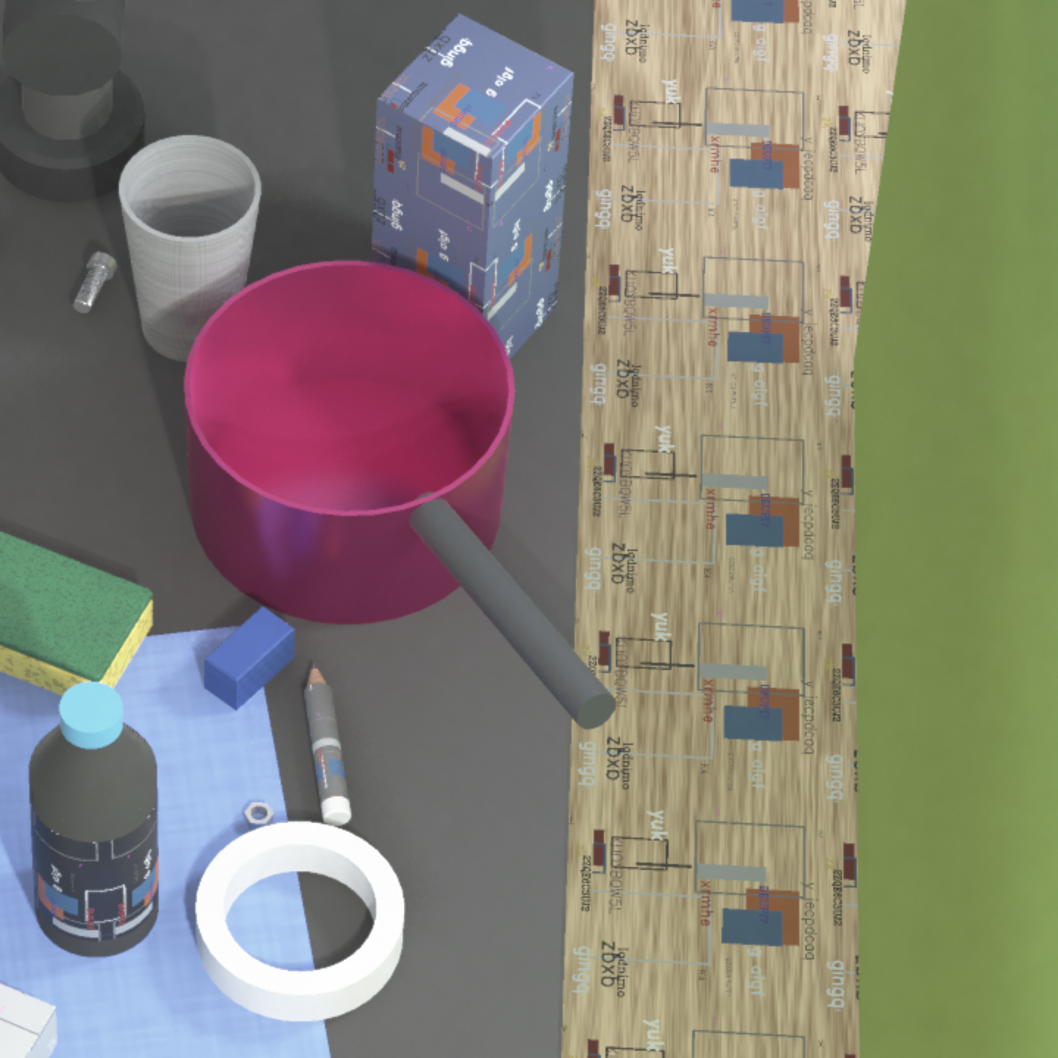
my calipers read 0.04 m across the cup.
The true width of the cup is 0.04 m.
